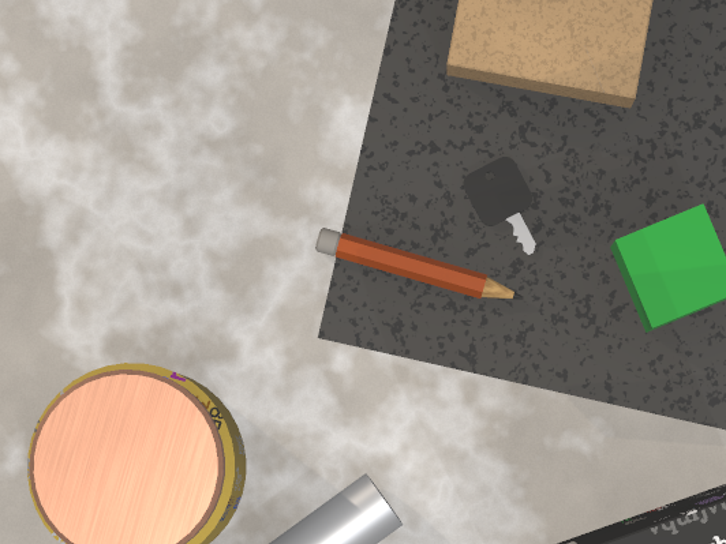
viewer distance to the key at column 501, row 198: 129.7 cm
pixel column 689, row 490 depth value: 128.9 cm
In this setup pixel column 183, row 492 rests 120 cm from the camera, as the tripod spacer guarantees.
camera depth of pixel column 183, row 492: 120 cm
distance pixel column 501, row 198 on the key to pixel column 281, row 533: 17.2 cm
